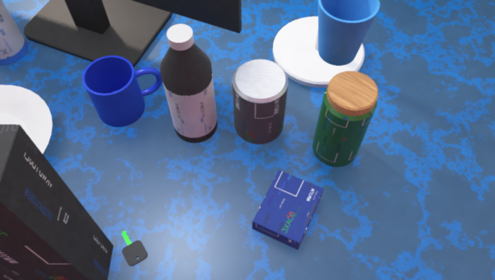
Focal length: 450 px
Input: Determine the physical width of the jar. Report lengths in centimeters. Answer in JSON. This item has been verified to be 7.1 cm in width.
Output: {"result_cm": 7.1}
